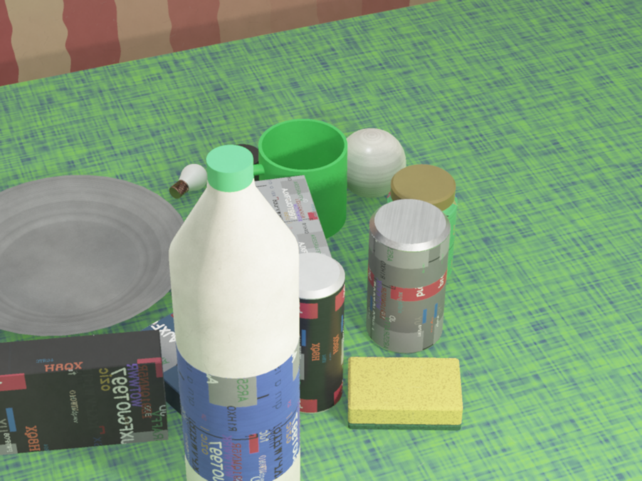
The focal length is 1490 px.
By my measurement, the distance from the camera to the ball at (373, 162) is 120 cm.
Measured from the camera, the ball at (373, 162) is 120 cm away.
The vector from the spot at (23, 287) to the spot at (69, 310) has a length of 4.7 cm.
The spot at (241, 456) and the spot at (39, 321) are 24.8 cm apart.
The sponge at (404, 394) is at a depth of 103.5 cm.
